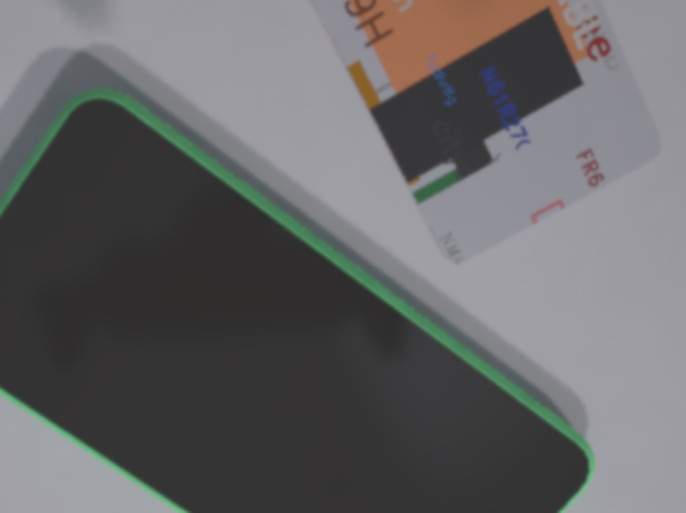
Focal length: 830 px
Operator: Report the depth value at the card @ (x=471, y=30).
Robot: 190mm
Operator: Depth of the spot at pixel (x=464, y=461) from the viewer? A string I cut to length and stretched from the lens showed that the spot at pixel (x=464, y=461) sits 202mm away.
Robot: 202mm
